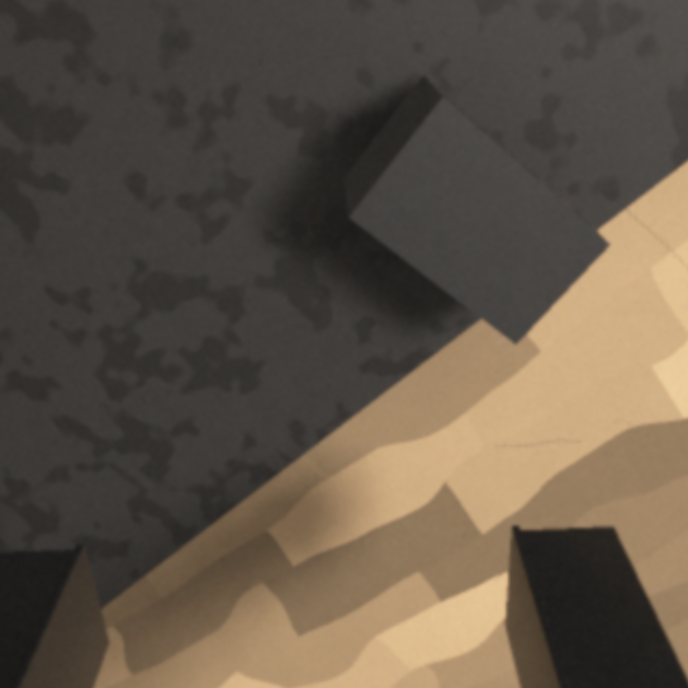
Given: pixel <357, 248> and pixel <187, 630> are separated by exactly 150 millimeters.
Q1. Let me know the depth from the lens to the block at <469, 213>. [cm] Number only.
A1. 17.6

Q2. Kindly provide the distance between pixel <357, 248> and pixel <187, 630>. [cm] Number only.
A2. 15

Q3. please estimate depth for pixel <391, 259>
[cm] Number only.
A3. 21.6

